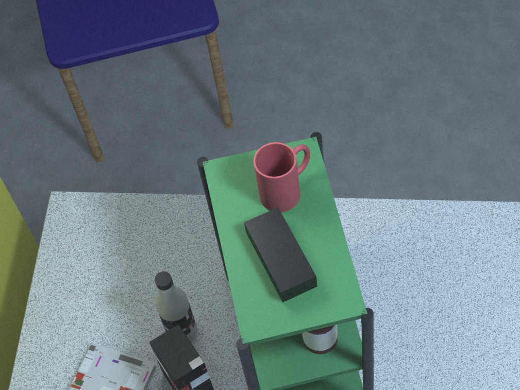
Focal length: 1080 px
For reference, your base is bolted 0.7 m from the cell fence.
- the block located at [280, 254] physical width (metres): 0.07
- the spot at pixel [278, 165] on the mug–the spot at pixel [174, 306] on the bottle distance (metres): 0.4
